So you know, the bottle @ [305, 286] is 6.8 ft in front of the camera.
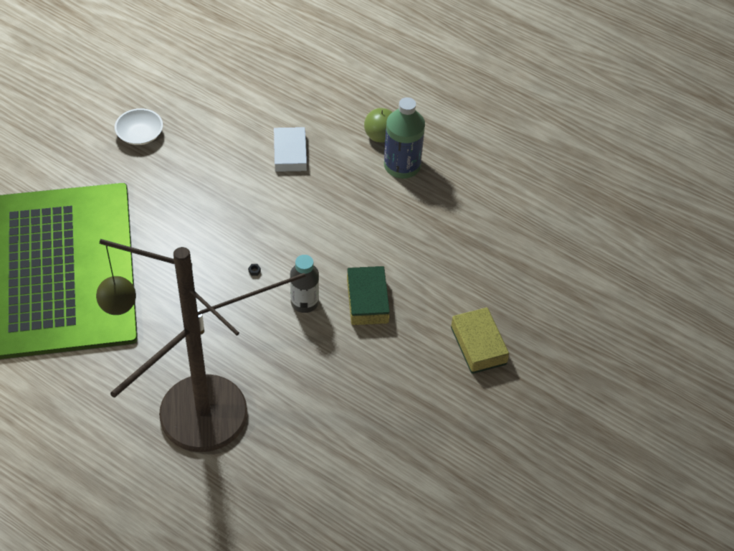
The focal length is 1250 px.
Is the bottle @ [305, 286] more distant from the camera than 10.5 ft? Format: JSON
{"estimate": false}

